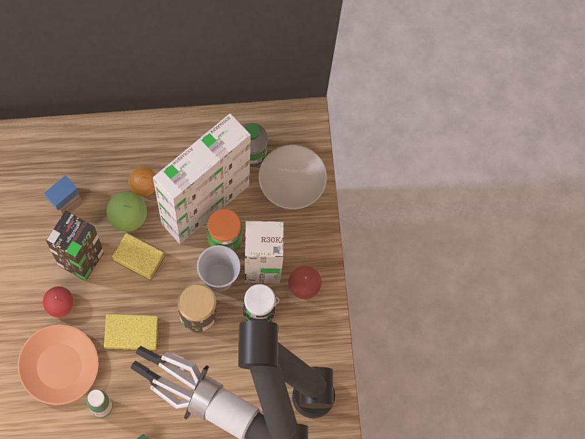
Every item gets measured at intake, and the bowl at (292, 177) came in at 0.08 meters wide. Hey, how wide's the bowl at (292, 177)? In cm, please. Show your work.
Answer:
Actual span = 8.0 cm (from the question)
No estimate is needed, so the answer is 8.0 cm.
